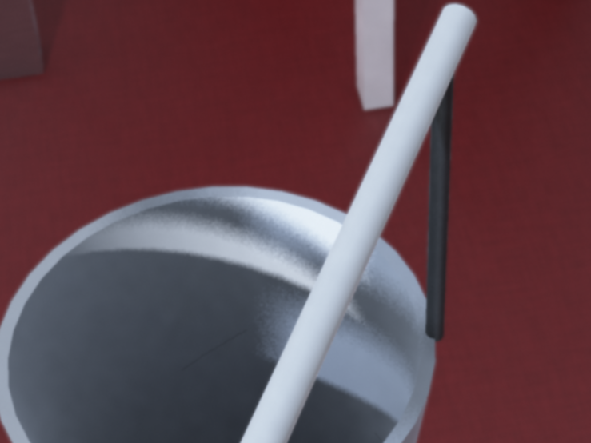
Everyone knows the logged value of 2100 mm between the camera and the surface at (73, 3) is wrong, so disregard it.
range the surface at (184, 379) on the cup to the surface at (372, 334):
55 mm
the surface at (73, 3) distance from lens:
2237 mm
